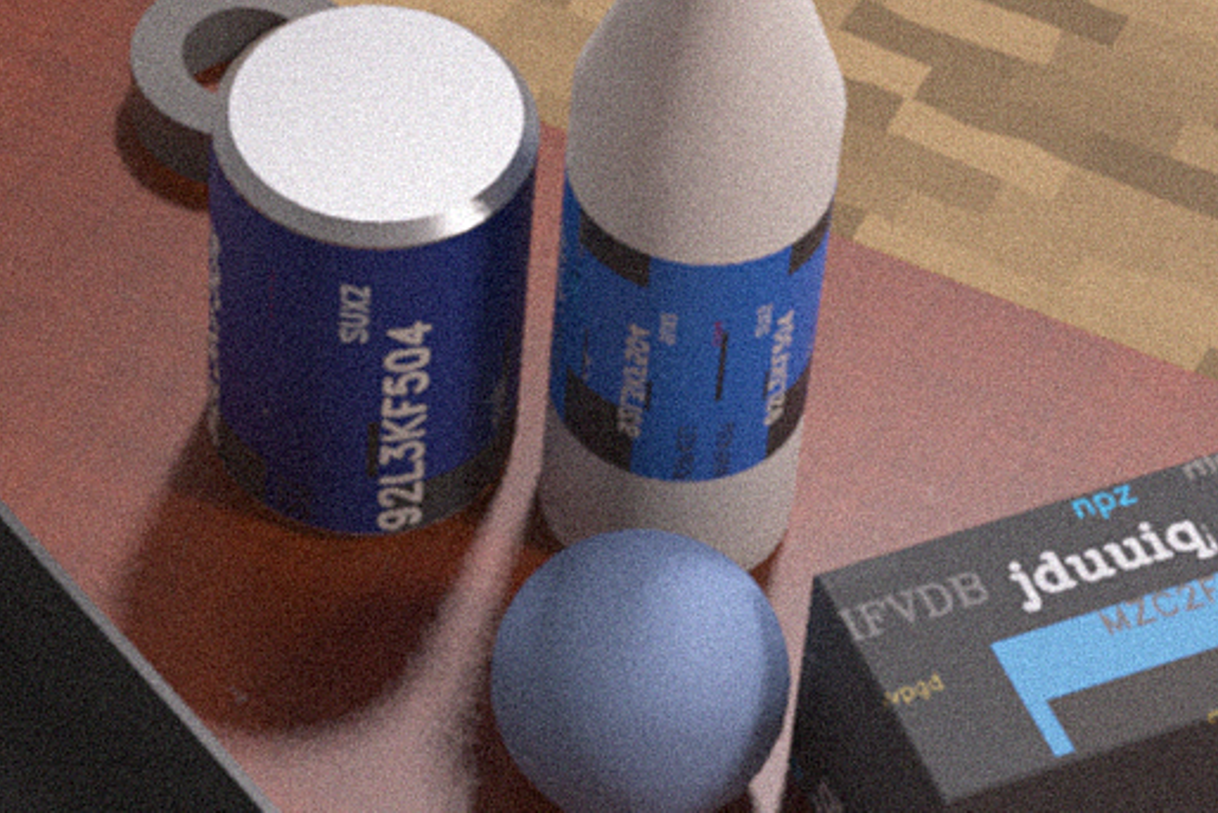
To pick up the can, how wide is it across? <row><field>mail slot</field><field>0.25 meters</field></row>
Approx. 0.07 meters
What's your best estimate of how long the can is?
Approx. 0.13 meters
